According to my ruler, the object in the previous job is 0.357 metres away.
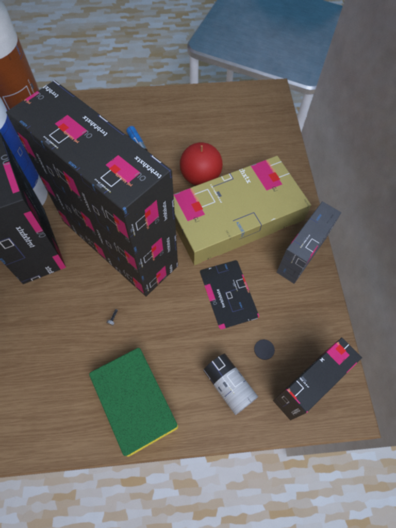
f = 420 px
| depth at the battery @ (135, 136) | 0.642 metres |
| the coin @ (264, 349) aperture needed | 0.025 metres |
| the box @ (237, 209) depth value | 0.557 metres |
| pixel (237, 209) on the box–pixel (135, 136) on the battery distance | 0.21 metres |
